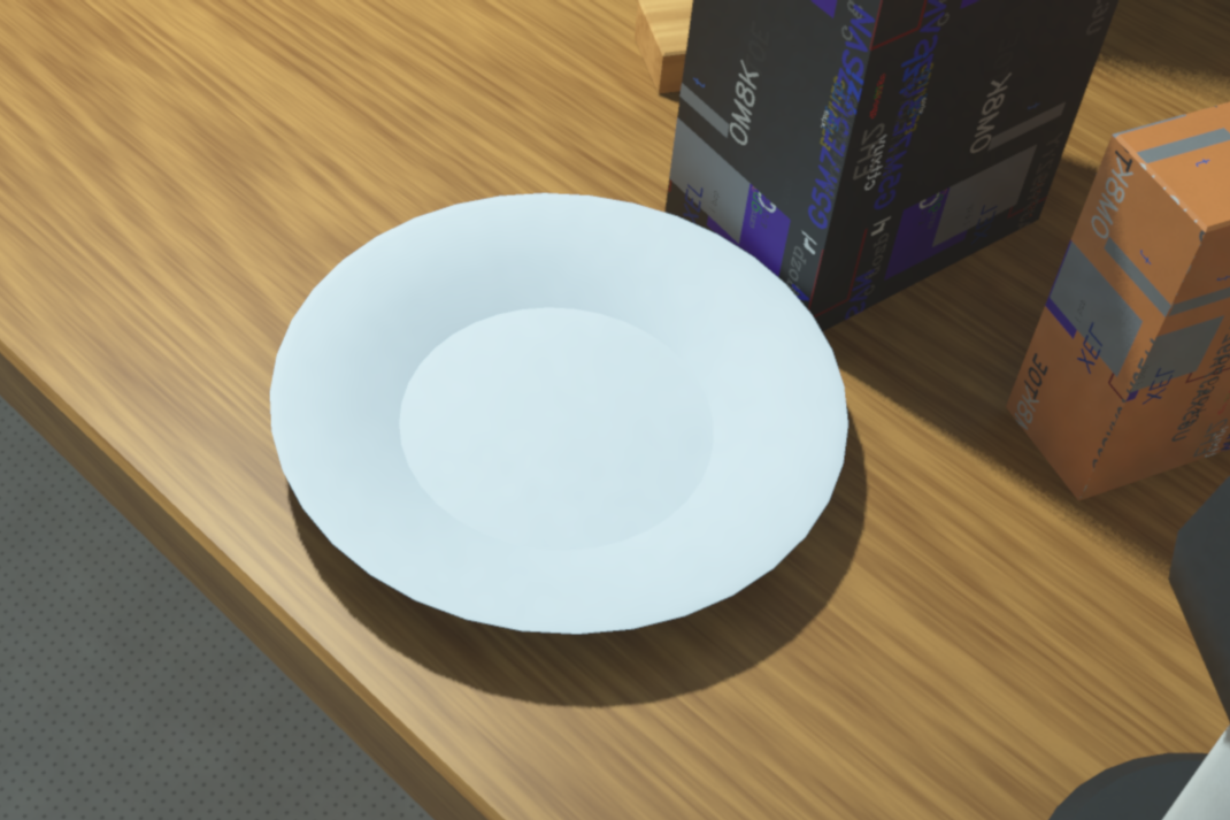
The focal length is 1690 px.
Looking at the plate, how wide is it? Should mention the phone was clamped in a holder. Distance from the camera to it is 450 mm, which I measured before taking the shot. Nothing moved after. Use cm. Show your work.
Depth = 45.0 cm (your figure)
Opposite edges: (270, 396), (846, 429)
Apparent size = √((846 − 270)² + (429 − 396)²) = 577 px
Actual size = depth × apparent size ÷ focal length = 45.0 × 577 ÷ 1690 = 15.4 cm
